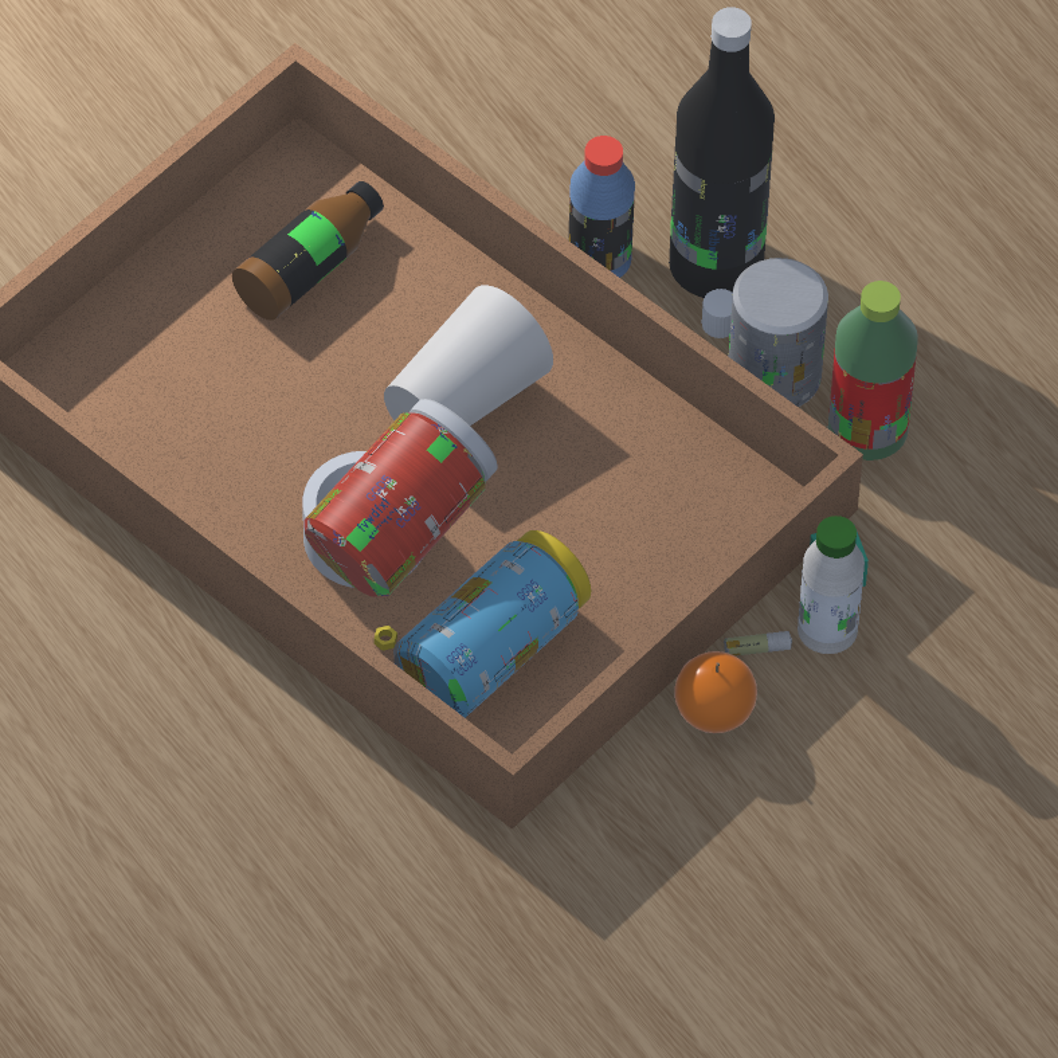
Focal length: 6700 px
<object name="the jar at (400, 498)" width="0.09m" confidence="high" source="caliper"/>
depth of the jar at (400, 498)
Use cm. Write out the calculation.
True size ≈ 9.0 cm (your figure)
Opposite edges: (358, 459), (442, 535)
Size in pixels = √((442 − 358)² + (535 − 459)²) = 113 px
Depth = focal length × true size / size in pixels = 6700 × 9.0 / 113 = 533.6 cm
